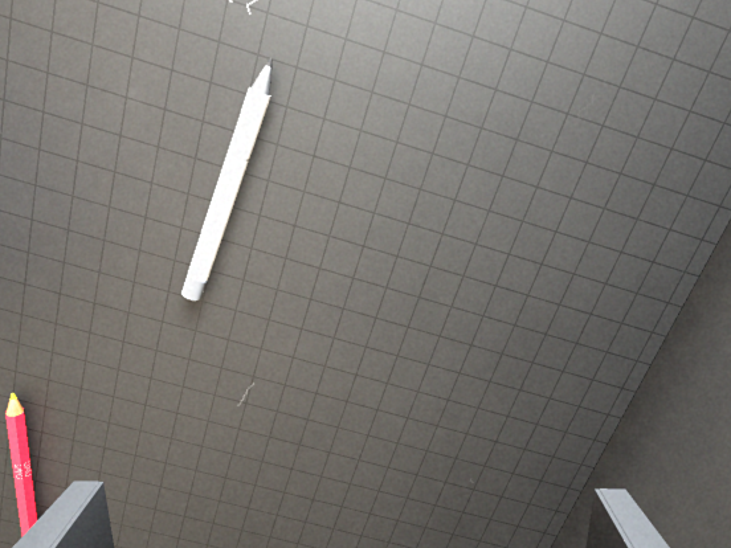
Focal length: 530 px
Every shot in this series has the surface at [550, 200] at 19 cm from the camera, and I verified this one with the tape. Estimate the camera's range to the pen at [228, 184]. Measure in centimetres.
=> The camera sees the pen at [228, 184] at a depth of 18.1 cm.
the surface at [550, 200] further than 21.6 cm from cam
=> no
